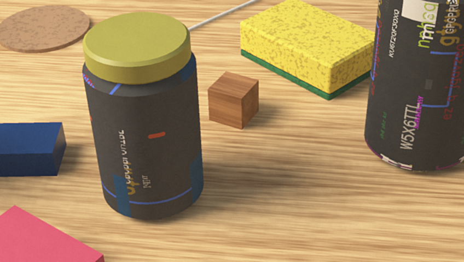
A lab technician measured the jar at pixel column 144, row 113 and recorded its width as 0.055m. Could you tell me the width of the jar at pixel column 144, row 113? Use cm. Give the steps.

Real size ≈ 5.5 cm, as given
Answer: 5.5 cm
